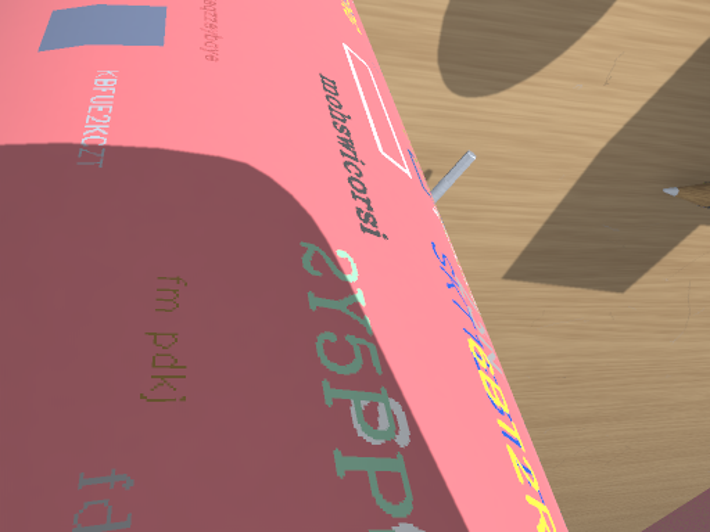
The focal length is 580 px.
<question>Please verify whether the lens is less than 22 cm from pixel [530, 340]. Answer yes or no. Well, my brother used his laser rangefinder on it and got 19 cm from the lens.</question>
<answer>Yes</answer>
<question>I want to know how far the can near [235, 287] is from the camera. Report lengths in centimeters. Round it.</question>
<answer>2</answer>
